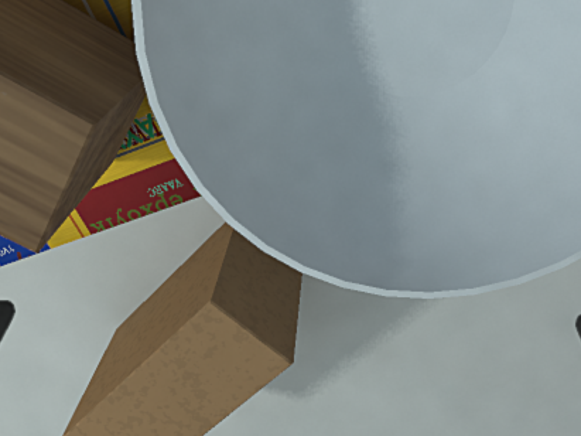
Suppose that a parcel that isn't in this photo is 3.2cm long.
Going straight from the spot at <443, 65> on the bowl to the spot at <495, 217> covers 7cm.
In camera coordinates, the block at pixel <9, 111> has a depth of 20.8cm.
